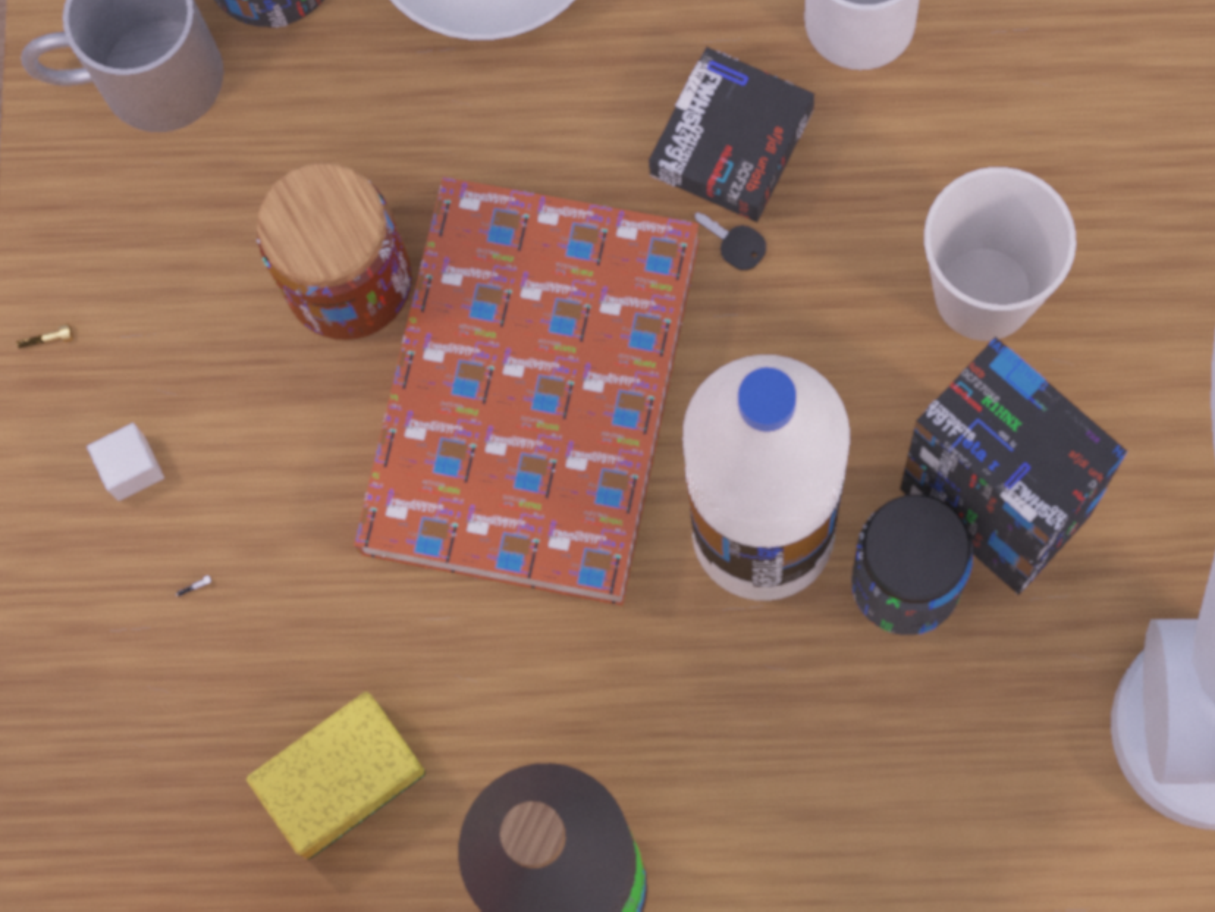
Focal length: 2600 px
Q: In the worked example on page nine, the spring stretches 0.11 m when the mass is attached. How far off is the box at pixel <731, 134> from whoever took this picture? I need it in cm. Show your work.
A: True size ≈ 7.9 cm
Opposite edges: (676, 106), (786, 161)
Apparent size = √((786 - 676)² + (161 - 106)²) = 123 px
Distance from the camera = focal length · true size / apparent size = 2600 · 7.9 / 123 = 167.0 cm
